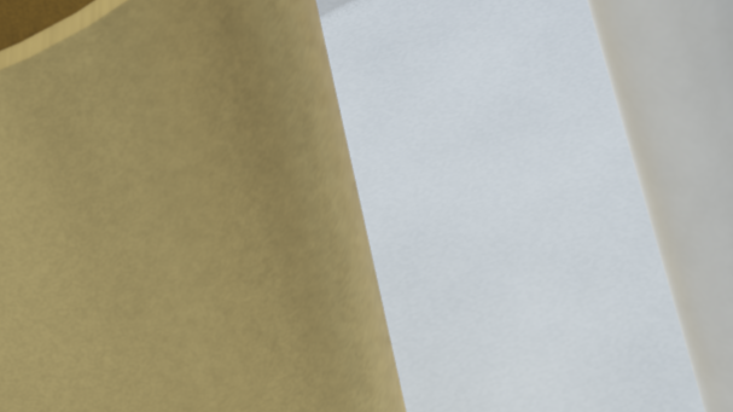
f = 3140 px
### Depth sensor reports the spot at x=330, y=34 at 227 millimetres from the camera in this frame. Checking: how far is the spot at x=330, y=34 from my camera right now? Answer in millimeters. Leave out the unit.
227

